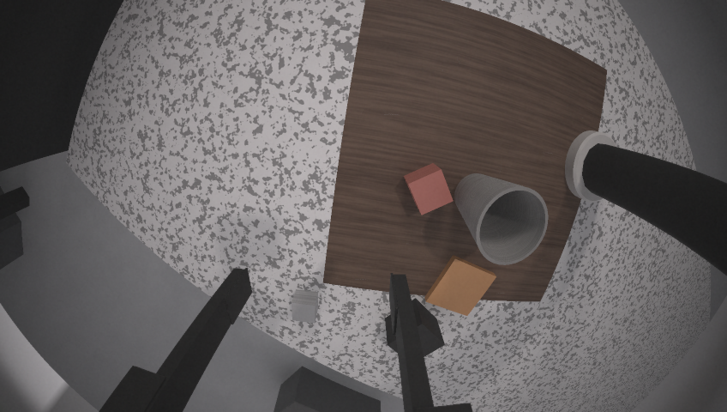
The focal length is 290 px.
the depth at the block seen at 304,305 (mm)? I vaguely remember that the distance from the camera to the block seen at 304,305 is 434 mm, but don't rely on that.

317 mm.

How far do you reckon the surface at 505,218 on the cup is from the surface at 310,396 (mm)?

1257 mm.

